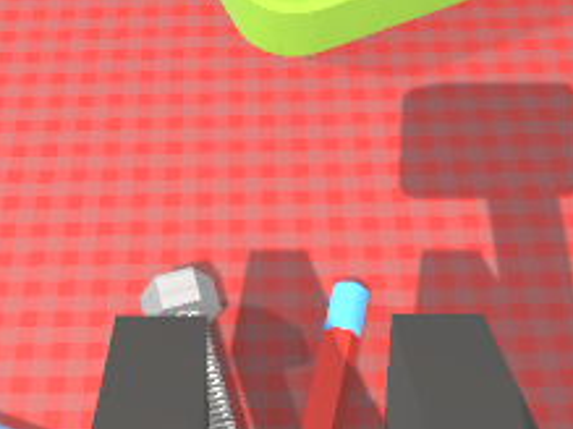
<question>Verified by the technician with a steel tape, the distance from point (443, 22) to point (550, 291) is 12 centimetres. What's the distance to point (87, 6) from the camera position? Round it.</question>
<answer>around 39 centimetres</answer>
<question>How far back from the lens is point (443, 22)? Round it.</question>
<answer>around 39 centimetres</answer>
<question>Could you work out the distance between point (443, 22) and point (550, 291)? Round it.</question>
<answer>12 centimetres</answer>
